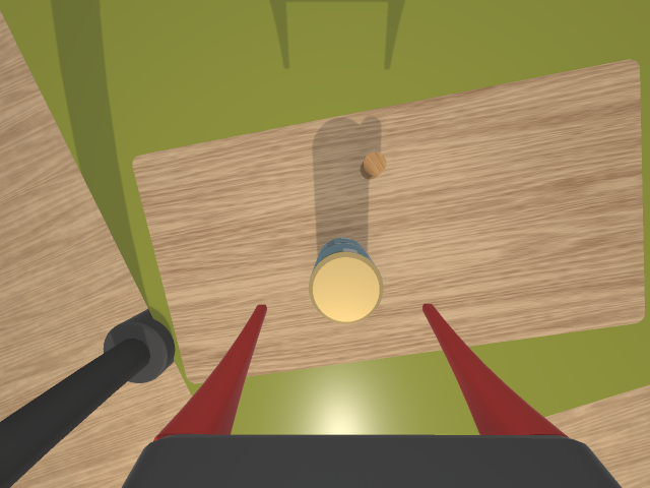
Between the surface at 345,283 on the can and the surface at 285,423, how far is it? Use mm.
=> 287 mm.
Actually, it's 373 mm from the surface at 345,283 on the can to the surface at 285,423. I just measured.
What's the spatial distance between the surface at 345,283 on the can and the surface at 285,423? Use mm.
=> 373 mm.
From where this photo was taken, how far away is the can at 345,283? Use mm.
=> 299 mm.
